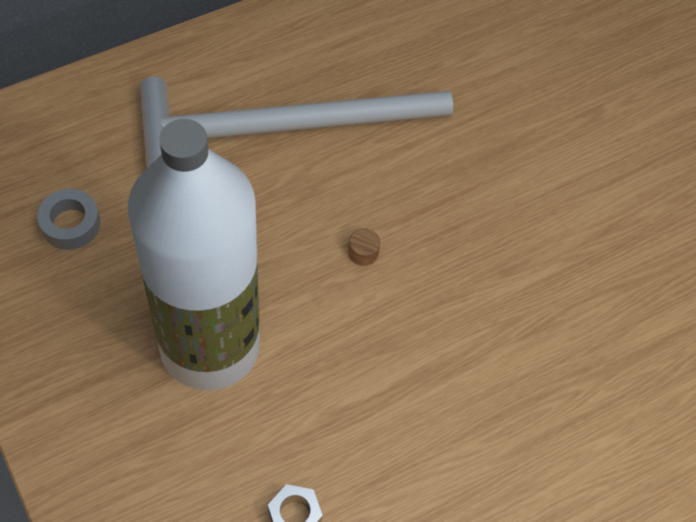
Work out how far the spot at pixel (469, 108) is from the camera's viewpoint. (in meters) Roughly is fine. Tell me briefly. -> 1.1 meters.
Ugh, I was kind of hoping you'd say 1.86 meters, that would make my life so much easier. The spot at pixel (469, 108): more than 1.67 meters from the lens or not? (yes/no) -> no
